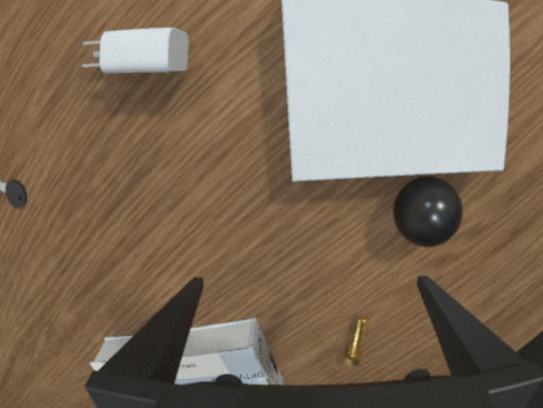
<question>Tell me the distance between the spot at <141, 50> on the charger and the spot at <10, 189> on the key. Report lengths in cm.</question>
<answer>16.9 centimetres.</answer>
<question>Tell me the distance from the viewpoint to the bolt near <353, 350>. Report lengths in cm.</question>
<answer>25 centimetres.</answer>
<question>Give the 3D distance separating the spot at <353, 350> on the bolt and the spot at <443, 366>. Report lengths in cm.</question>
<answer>10.3 centimetres.</answer>
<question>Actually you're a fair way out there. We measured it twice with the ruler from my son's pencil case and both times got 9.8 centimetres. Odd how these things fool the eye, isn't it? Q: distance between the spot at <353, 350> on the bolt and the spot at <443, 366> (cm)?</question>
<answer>9.8 centimetres.</answer>
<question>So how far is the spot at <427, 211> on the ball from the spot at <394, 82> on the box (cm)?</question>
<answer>6.7 centimetres.</answer>
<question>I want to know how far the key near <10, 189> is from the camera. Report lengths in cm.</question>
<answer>21.2 centimetres.</answer>
